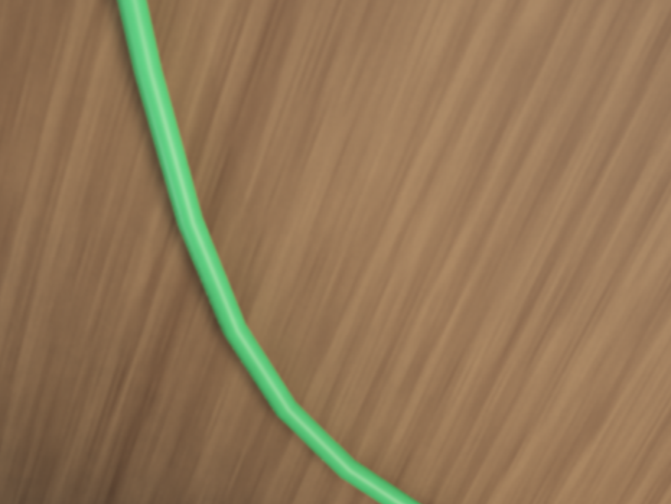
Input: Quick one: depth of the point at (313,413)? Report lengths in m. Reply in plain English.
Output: Looks like 0.132 metres.
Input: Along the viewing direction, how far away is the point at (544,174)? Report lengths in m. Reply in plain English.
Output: Roughly 0.123 metres from the viewpoint.
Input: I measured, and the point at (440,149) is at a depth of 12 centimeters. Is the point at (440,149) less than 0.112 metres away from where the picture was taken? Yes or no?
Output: No
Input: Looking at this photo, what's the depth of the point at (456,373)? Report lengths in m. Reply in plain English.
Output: 0.132 metres from the camera.
